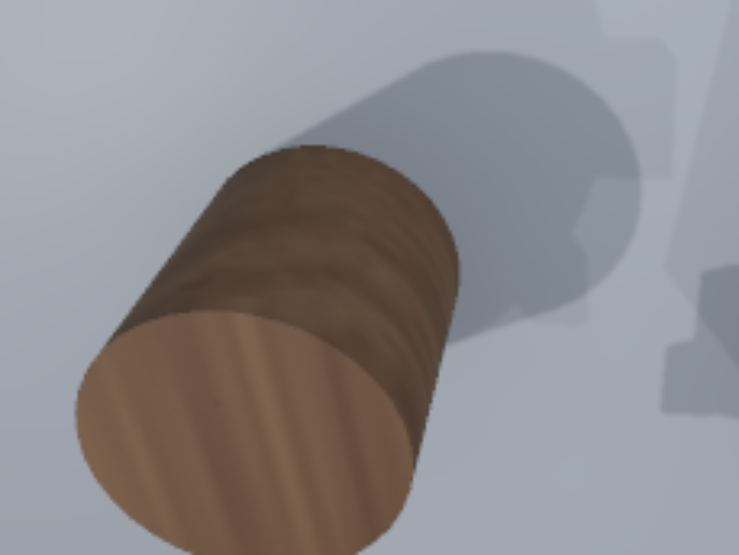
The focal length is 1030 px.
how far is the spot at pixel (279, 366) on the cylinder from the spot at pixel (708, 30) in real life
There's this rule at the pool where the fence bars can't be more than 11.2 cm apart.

6.6 cm

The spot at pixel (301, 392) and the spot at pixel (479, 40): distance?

5.1 cm

